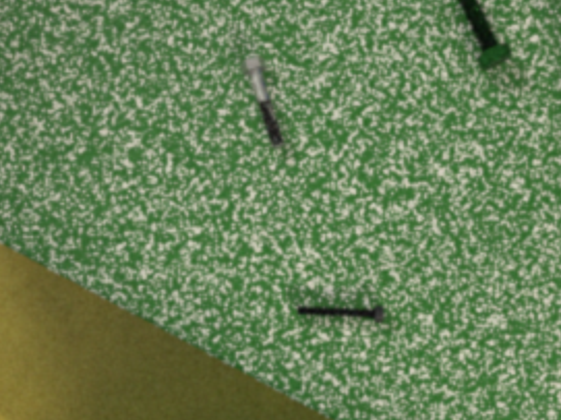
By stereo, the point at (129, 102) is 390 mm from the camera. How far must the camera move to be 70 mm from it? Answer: Going by the figure you gave, it's 320 mm.
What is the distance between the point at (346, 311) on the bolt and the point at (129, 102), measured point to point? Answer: It comes to 142 mm.
